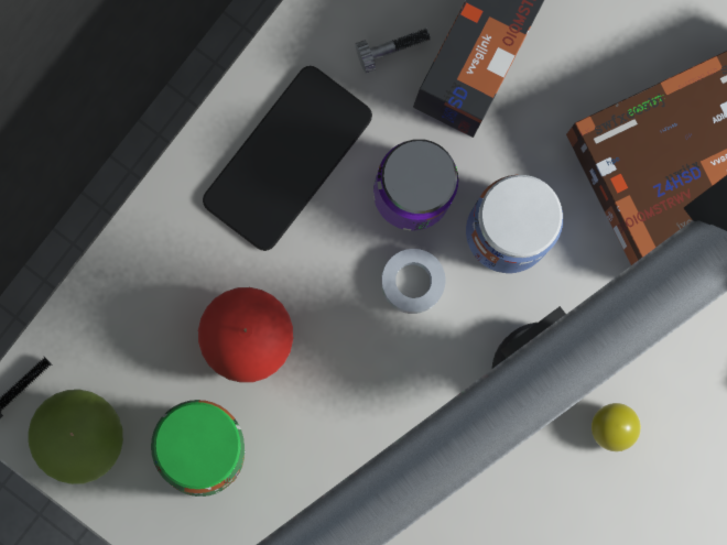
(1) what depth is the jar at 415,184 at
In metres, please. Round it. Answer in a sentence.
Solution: Measured from the camera, the jar at 415,184 is 2 m away.
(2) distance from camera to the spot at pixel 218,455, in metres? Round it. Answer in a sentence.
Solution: The spot at pixel 218,455 is at a depth of 2 m.
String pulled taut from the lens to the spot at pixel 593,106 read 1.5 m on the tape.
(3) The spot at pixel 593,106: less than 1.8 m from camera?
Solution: yes
